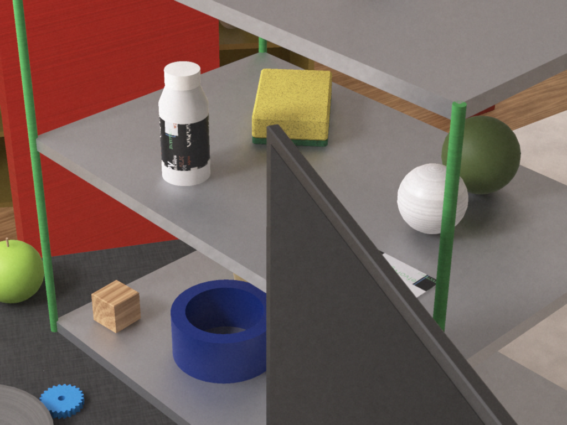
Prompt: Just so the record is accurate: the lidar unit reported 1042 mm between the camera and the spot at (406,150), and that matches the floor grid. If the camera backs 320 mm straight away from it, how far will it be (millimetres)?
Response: 1362

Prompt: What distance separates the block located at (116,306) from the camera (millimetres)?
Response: 1130

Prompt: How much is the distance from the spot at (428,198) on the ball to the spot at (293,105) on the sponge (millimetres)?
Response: 206

